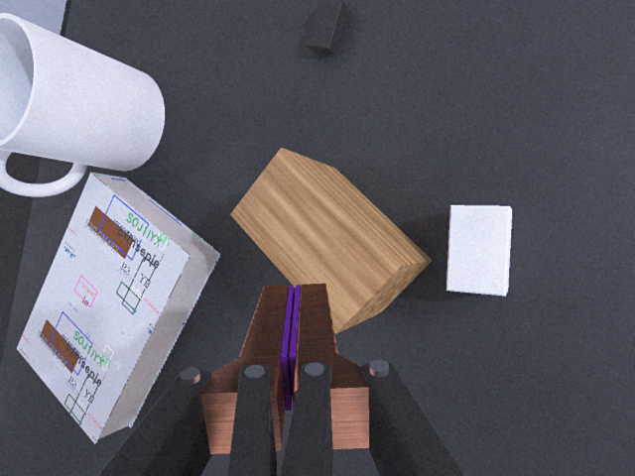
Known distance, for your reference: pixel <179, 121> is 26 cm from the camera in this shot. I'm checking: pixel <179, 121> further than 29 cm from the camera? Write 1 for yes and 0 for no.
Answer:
0
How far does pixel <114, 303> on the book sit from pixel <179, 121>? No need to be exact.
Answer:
I get 11 cm.
